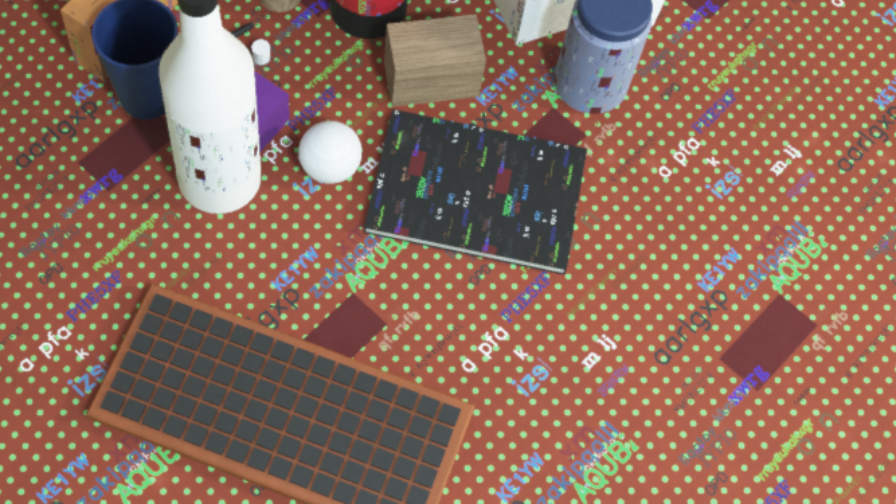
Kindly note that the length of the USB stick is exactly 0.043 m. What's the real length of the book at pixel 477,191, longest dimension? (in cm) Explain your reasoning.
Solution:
Depth ~ 135.5 cm
Edges: (378, 170), (576, 211)
Size in the image = sqrt((576 - 378)**2 + (211 - 170)**2) = 202 px
Focal length ~ 1490 px
Real size = depth * size in the image / focal length = 135.5 * 202 / 1490 = 18.4 cm
